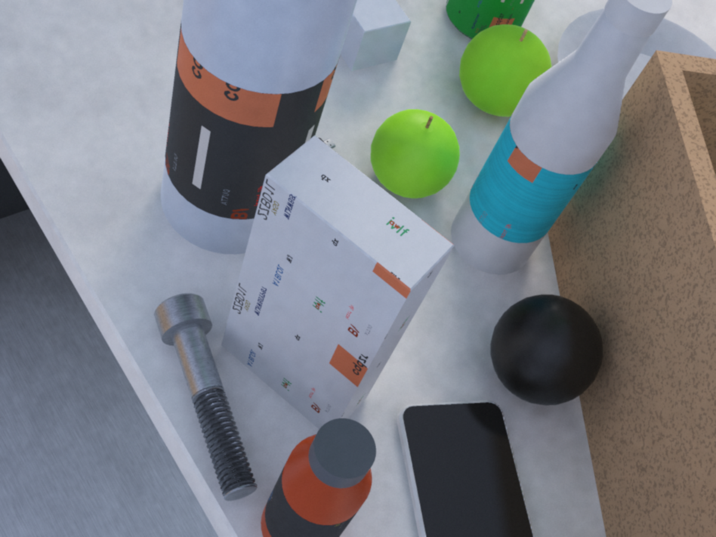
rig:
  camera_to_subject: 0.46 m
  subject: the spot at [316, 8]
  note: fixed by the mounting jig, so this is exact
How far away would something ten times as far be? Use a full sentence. Going by the figure you gave, it's 4.6 m.
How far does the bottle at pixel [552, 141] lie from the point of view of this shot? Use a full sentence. The camera sees the bottle at pixel [552, 141] at a depth of 0.56 m.
